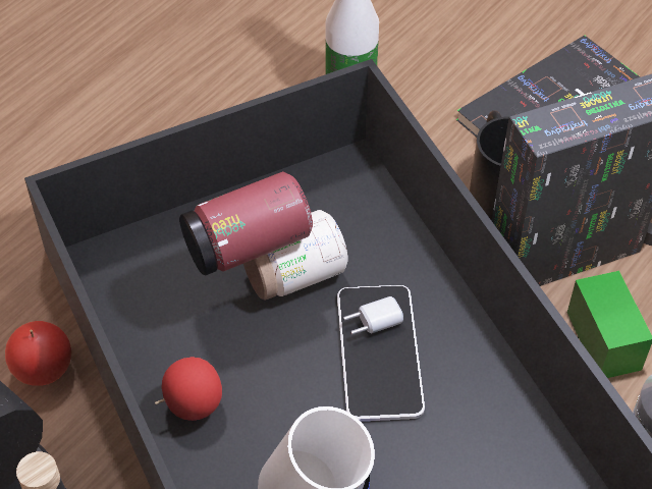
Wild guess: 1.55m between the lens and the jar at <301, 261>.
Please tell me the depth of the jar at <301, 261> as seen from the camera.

roughly 1.28m

